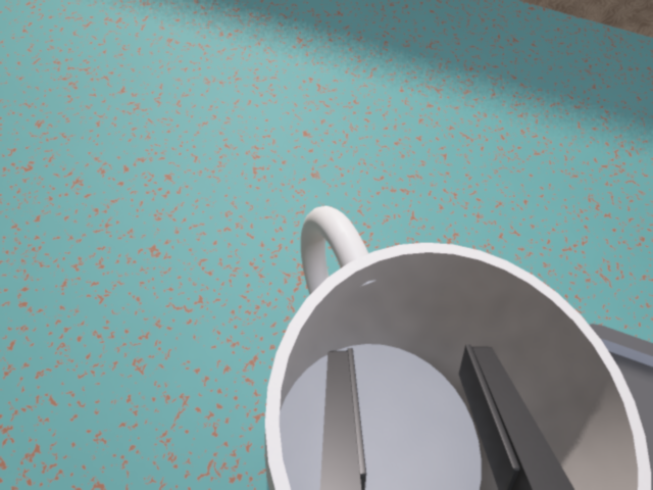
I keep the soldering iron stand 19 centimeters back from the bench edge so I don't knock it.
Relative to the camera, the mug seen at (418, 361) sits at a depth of 20 centimeters.
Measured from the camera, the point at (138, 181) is 23 centimeters away.
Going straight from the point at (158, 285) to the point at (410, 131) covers 17 centimeters.
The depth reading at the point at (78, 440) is 17 centimeters.
